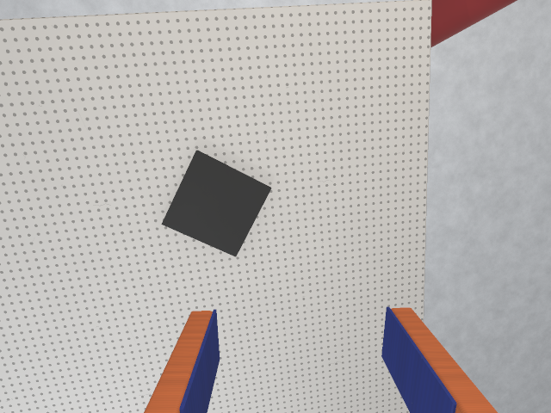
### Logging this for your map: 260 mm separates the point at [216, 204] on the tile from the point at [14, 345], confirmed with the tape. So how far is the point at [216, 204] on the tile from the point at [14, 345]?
I'll go with the given 260 mm.

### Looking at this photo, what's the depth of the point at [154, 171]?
266 mm.

